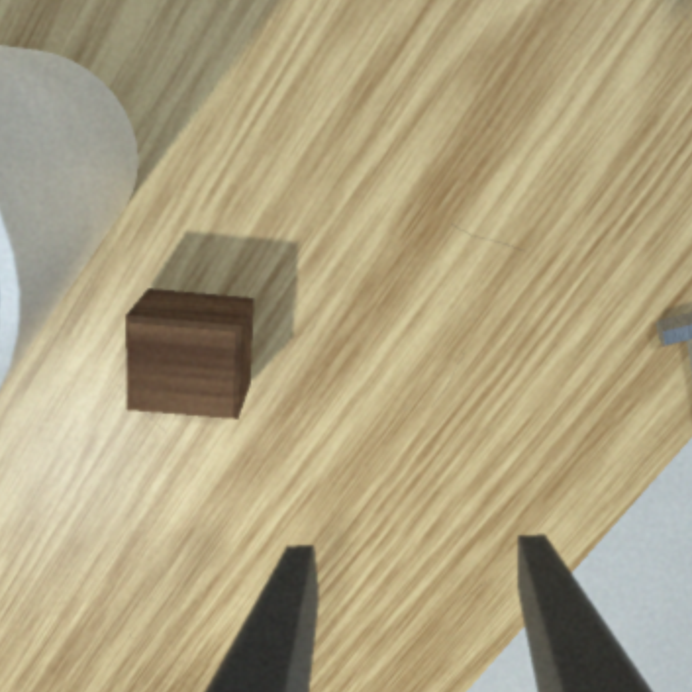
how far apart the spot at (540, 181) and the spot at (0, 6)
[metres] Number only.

0.146

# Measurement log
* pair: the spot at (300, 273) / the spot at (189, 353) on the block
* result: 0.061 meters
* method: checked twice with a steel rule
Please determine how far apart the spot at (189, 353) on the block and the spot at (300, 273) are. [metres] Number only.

0.061

